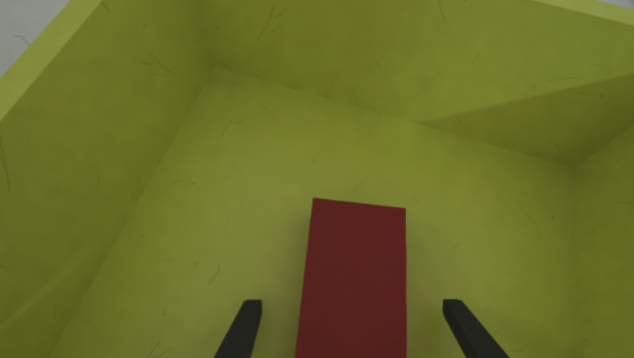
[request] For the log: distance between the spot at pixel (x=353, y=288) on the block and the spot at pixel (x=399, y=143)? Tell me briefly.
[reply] ~0.072 m
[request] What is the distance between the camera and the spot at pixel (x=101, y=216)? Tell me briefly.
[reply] Roughly 0.132 m from the viewpoint.
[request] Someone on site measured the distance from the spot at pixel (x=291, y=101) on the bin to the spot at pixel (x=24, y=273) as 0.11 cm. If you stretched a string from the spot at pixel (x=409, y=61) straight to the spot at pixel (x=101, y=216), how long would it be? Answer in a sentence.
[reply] They're about 0.121 m apart.
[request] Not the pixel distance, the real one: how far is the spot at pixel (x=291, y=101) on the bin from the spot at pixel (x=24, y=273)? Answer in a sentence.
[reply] Roughly 0.114 m. The 0.11 cm figure must have the wrong number or unit.
